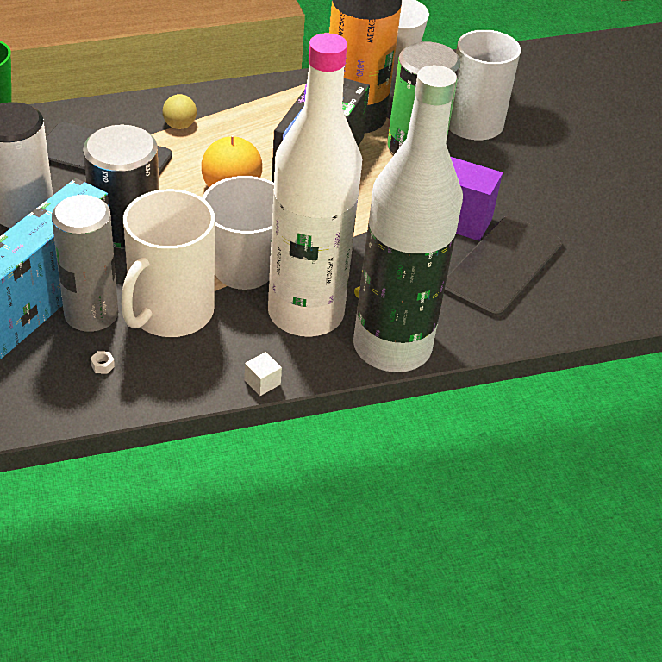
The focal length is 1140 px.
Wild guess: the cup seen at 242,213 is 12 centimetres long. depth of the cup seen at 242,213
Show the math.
Real span ≈ 11.0 cm
Edge pixels: (233, 287), (239, 176)
Span in pixels = √((239 − 233)² + (287 − 176)²) = 111 px
Distance = focal length × real span / span in pixels = 1140 × 11.0 / 111 = 113.0 cm
